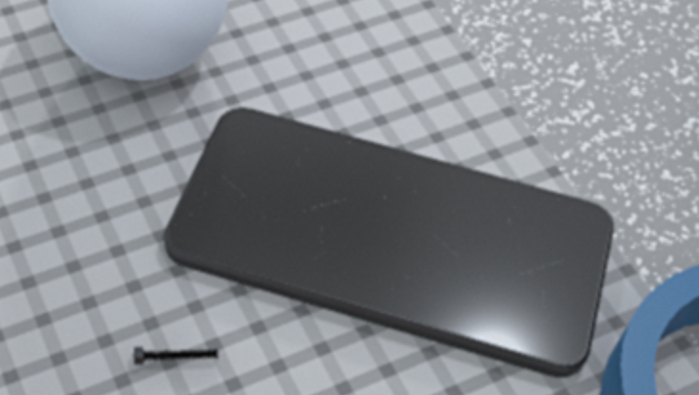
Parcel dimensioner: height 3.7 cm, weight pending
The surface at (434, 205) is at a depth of 37.8 cm.
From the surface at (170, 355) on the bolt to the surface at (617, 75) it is 21.6 cm.
